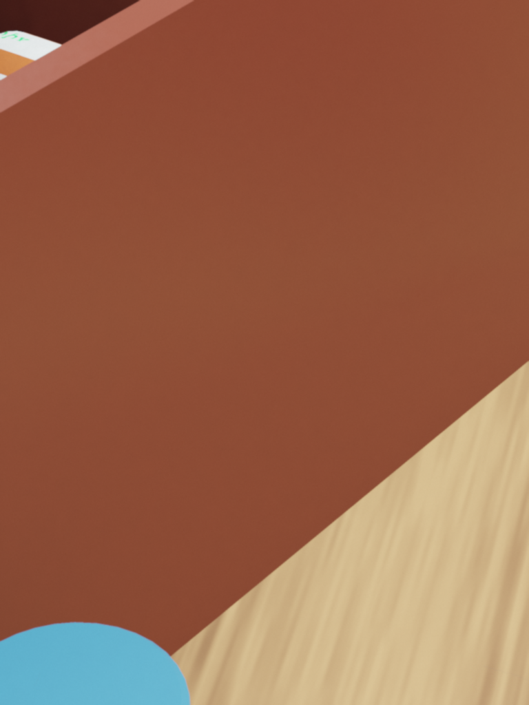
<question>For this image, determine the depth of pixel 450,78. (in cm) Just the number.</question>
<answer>70.5</answer>
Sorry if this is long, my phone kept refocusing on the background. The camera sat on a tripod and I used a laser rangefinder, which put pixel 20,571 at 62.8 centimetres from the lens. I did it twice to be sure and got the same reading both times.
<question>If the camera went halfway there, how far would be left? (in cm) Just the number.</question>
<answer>31.4</answer>
